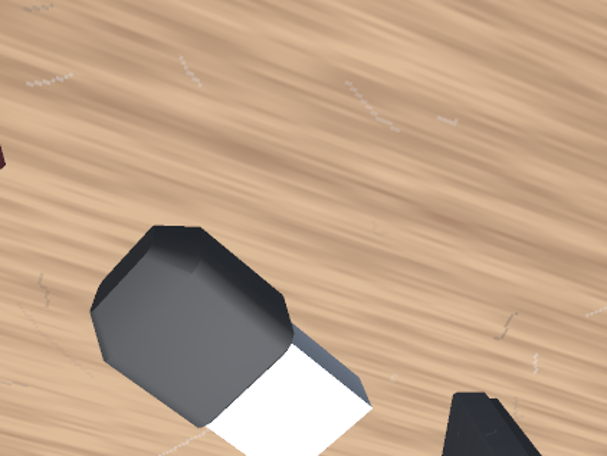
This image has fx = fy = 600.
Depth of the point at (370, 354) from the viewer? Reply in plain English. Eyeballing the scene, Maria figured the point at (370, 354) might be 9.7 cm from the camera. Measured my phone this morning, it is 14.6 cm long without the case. The point at (370, 354) sits about 11 cm away.
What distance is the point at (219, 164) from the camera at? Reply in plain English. 9.3 cm.
